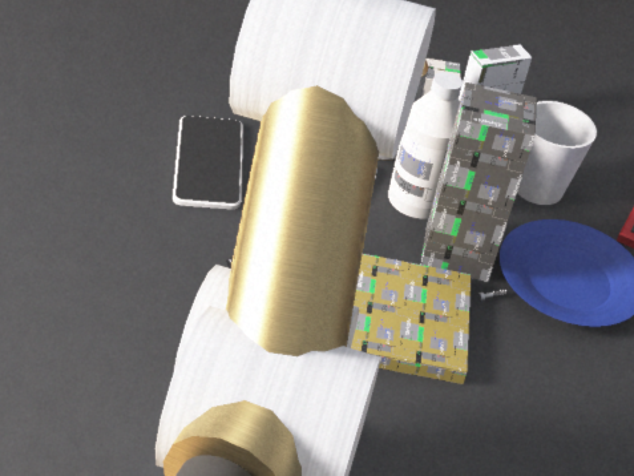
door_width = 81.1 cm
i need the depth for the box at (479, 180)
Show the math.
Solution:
True size ≈ 7.5 cm
Opposite edges: (441, 171), (515, 191)
Size in the image = √((515 - 441)² + (191 - 171)²) = 77 px
Focal length ≈ 1180 px
Distance = focal length × true size / size in the image = 1180 × 7.5 / 77 = 114.9 cm
